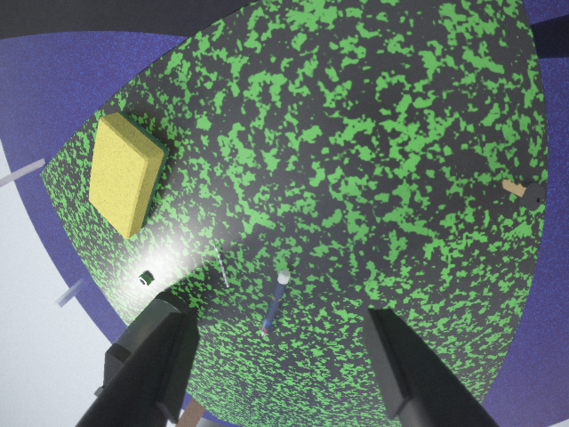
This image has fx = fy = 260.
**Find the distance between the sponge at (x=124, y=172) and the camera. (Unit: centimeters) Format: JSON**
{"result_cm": 20}

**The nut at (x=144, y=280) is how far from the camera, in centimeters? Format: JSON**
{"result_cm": 30.9}

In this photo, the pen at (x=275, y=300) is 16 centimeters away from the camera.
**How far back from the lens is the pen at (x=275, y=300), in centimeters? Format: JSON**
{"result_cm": 16}

